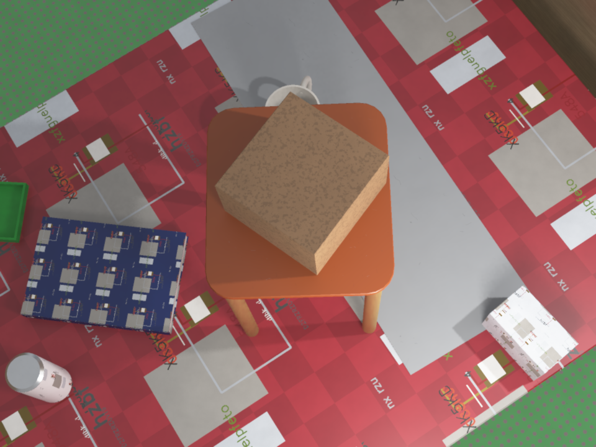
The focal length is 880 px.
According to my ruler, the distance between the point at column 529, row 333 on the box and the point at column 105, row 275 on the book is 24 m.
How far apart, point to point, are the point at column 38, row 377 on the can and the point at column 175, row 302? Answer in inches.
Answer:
~9.5 inches
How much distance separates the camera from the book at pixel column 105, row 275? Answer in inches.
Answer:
~52.1 inches
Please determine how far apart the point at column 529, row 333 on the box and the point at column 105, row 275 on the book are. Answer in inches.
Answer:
That 24 m doesn't fit this picture. I'd estimate 24.5 inches.
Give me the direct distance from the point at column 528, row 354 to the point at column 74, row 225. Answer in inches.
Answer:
~27.5 inches
